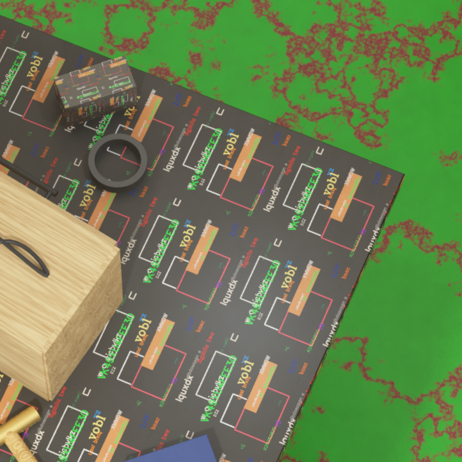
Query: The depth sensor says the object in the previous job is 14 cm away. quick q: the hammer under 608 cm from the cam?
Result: yep
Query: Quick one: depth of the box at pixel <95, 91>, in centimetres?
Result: 427
